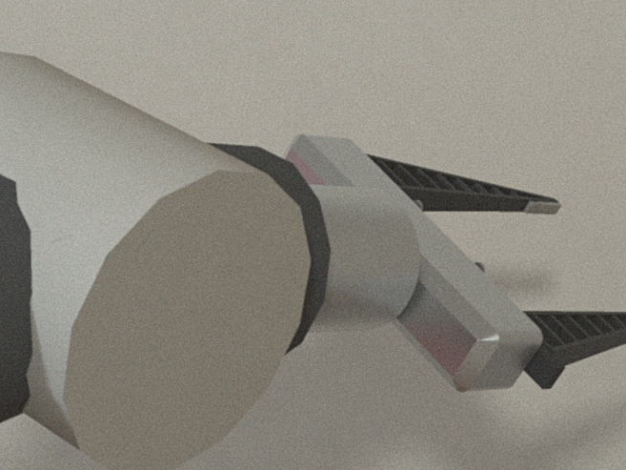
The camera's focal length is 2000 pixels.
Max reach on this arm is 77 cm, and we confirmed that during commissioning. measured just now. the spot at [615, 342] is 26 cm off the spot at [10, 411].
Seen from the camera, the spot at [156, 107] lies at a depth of 91 cm.
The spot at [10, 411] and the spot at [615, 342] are 26 cm apart.
